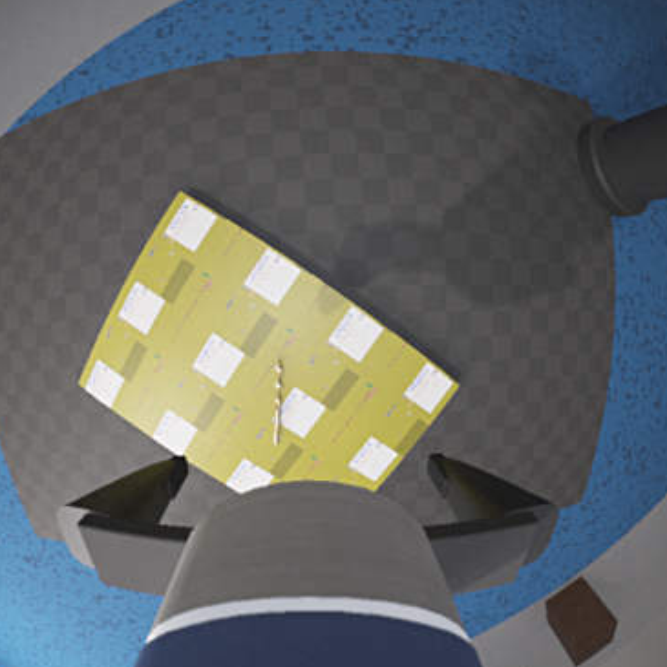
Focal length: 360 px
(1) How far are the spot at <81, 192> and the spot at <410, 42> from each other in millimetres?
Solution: 264
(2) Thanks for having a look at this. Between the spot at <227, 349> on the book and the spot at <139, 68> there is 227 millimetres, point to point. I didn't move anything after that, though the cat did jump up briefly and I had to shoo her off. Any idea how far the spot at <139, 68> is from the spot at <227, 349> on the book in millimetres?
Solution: 227
